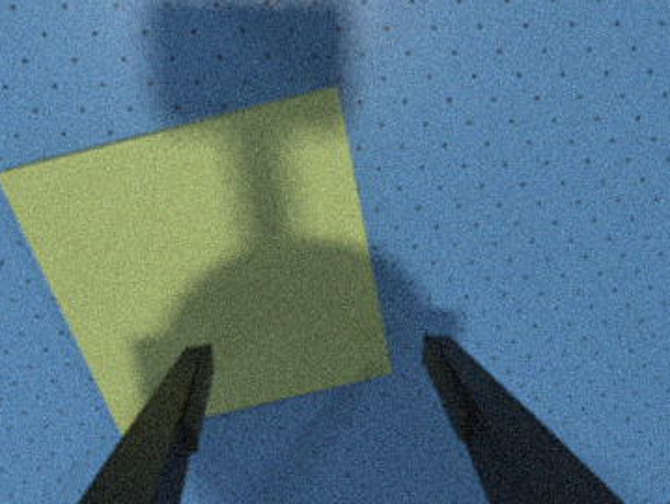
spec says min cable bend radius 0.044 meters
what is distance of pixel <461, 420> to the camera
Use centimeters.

12.8 centimetres

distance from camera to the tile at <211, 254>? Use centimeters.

15.9 centimetres

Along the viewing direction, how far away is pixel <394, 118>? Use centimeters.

15.7 centimetres

